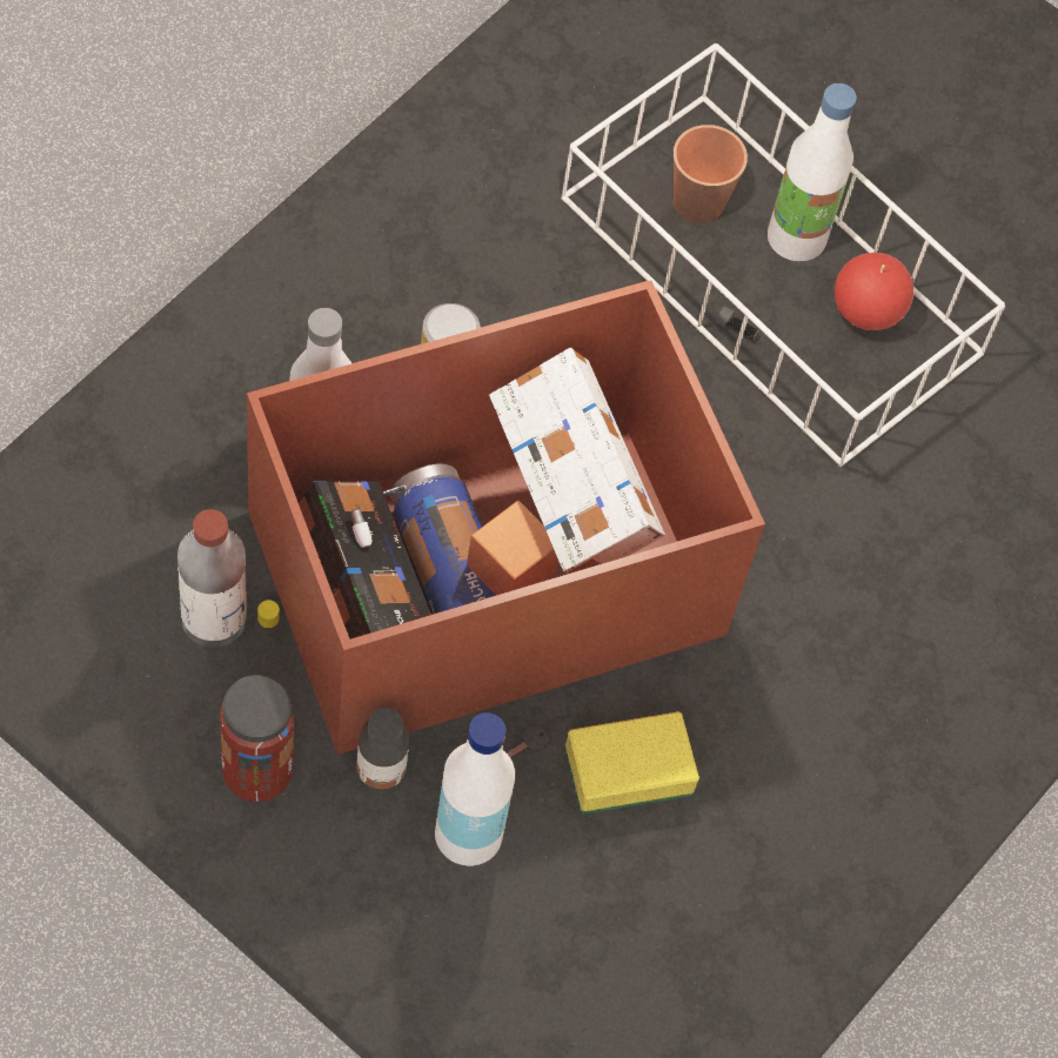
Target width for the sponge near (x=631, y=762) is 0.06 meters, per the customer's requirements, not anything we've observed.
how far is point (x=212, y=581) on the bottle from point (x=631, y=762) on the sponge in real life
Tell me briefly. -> Straight-line distance, point (x=631, y=762) on the sponge to point (x=212, y=581) on the bottle: 0.41 meters.
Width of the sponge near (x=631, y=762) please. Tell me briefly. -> The physical width of the sponge near (x=631, y=762) comes out to 0.08 meters.
